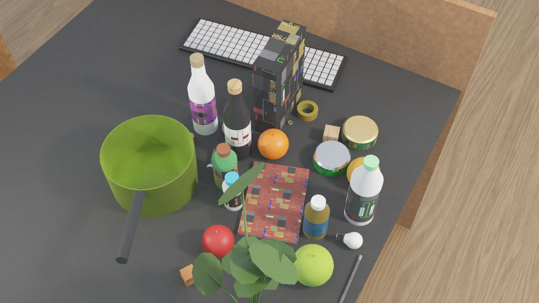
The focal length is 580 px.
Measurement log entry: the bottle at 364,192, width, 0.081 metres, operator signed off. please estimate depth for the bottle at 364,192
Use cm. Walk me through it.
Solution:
Physical span: about 8.1 cm (your figure)
Opposite edges: (349, 186), (380, 193)
Apparent span = sqrt((380 - 349)^2 + (193 - 186)^2) = 32 px
Distance from the camera = focal length * physical span / apparent span = 580 * 8.1 / 32 = 146.8 cm
